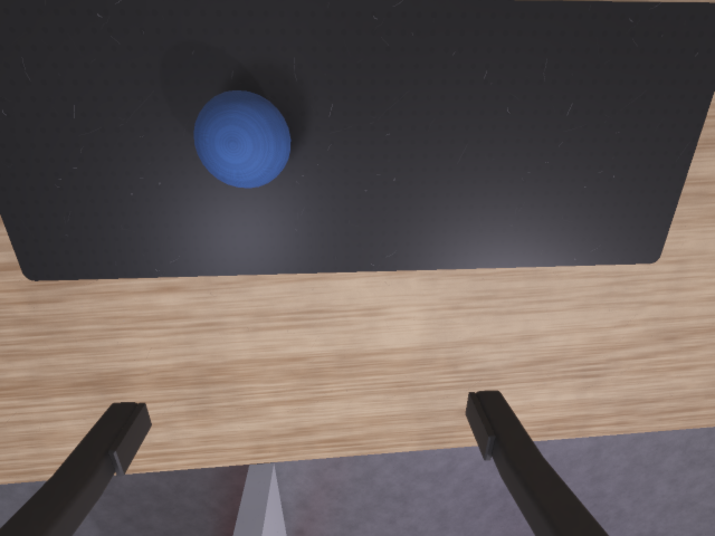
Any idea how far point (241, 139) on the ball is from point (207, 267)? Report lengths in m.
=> approx. 0.145 metres
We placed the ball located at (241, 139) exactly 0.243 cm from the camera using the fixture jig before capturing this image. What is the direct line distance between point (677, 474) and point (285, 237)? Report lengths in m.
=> approx. 1.969 metres
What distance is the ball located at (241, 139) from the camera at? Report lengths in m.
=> I think there's been a mix-up: it looks like 0.243 metres, not 0.243 cm.
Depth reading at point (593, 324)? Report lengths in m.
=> approx. 0.397 metres
